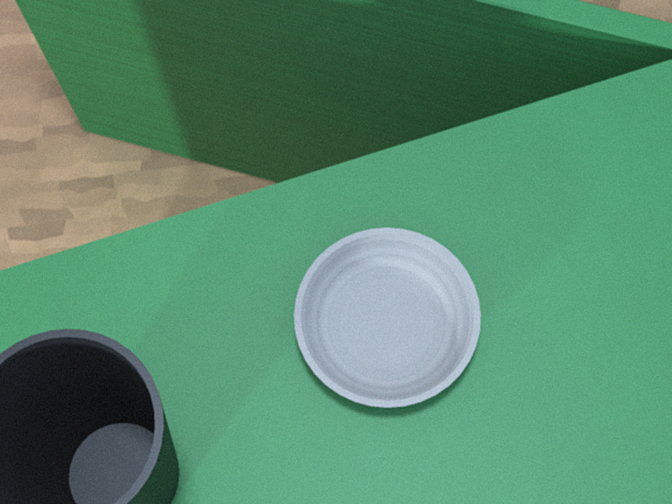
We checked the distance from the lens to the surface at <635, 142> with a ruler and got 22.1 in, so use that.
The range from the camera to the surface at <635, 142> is 22.1 in.
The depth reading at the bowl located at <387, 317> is 21 in.
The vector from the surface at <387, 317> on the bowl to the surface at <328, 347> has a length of 1.2 in.
